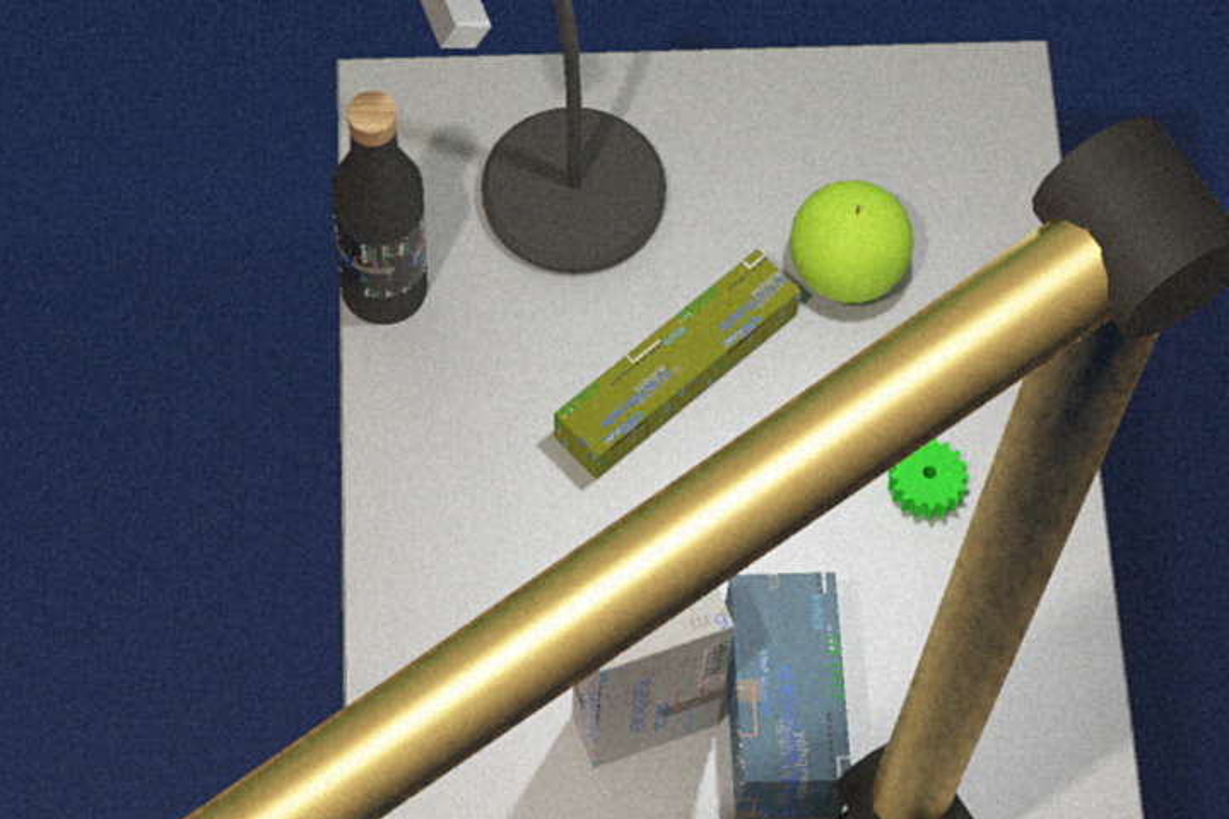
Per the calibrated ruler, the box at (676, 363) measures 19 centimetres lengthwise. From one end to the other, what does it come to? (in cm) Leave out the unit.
19

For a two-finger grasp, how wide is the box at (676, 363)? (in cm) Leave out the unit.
5

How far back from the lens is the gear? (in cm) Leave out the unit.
208

